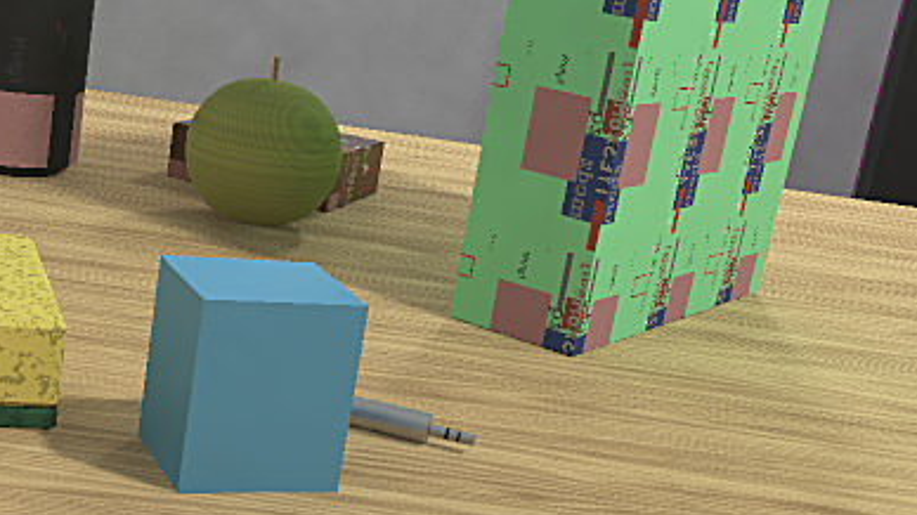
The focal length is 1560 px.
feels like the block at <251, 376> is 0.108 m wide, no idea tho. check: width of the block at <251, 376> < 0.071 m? yes
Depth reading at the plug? 0.456 m
